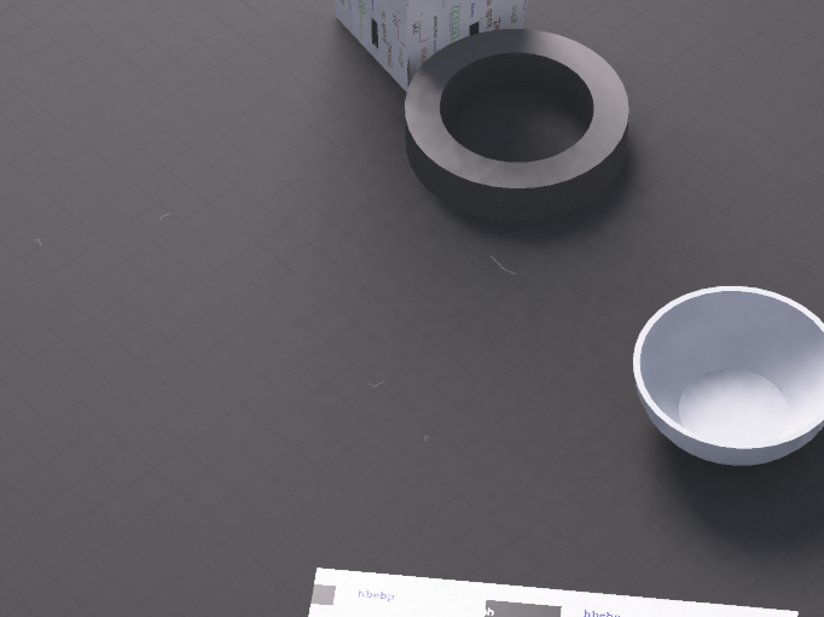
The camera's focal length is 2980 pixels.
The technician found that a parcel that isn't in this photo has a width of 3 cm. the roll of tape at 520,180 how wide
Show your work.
Distance from the camera ~ 145.8 cm
Edge pixels: (405, 125), (627, 125)
Size in the image = 627 - 405 = 222 px
True size = distance from the camera * size in the image / focal length = 145.8 * 222 / 2980 = 10.9 cm
